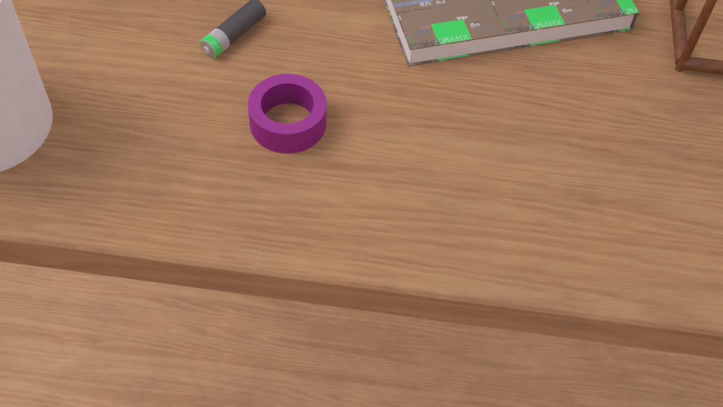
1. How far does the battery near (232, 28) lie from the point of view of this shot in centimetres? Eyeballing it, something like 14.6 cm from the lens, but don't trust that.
Roughly 59.4 cm.
